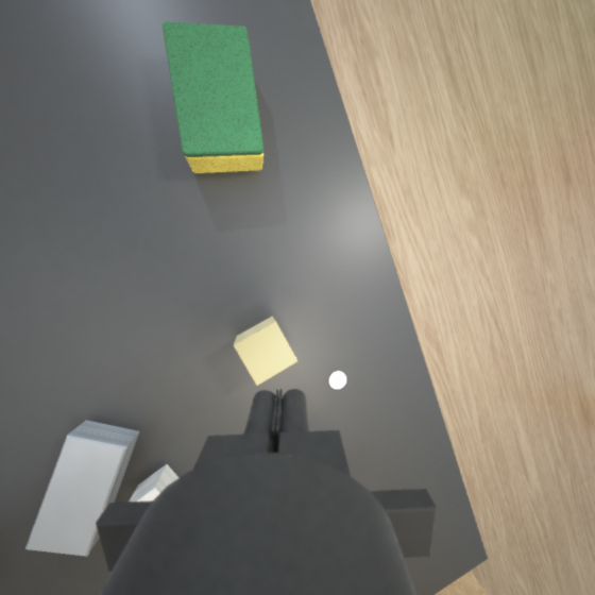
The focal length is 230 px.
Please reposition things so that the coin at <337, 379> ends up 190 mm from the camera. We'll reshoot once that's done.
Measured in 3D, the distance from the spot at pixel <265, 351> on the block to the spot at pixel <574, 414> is 2223 mm.
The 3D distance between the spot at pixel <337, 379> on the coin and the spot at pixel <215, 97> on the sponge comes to 280 mm.
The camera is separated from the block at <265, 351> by 198 mm.
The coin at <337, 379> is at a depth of 252 mm.
